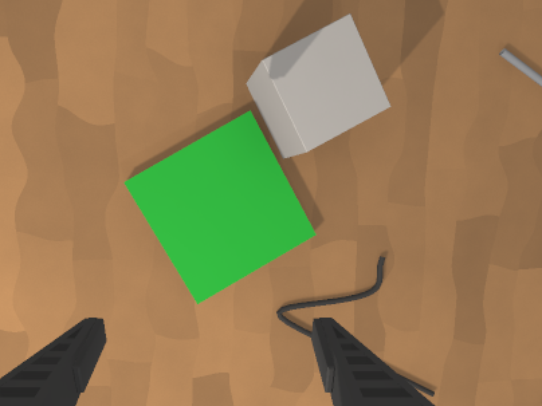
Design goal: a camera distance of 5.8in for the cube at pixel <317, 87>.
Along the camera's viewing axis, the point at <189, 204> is 10.1in out.
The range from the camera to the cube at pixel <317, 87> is 9in.
